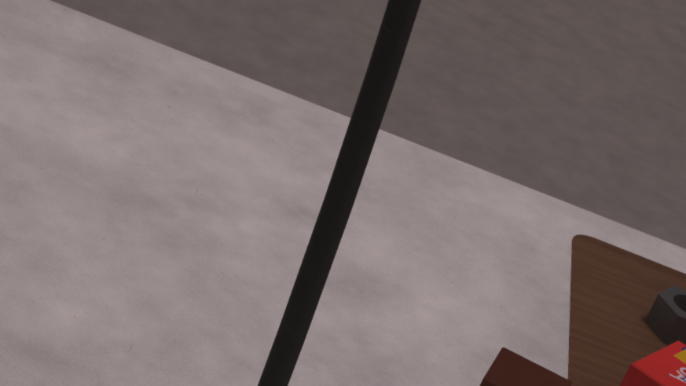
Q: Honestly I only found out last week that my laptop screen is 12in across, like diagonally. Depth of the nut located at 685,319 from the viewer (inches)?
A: 38.5in
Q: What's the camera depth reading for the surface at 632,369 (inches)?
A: 34.5in
